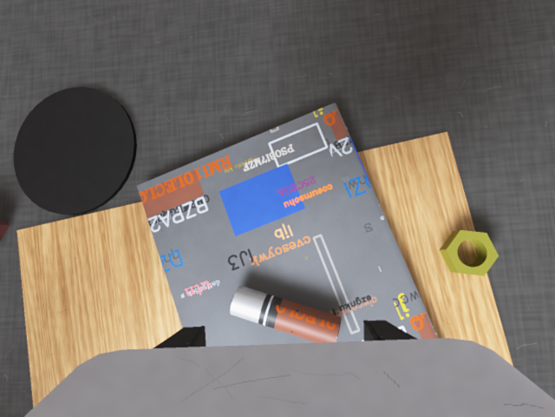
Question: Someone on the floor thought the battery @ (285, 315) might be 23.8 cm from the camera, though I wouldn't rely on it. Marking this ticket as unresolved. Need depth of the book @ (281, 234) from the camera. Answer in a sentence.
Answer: The book @ (281, 234) has a depth from the camera of 23.2 cm.

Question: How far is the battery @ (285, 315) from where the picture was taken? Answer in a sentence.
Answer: The camera sees the battery @ (285, 315) at a depth of 20.8 cm.

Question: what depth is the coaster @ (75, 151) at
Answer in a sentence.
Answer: The depth of the coaster @ (75, 151) is 26.6 cm.

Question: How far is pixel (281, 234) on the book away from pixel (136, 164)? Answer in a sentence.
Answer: The vector from pixel (281, 234) on the book to pixel (136, 164) has a length of 12.2 cm.

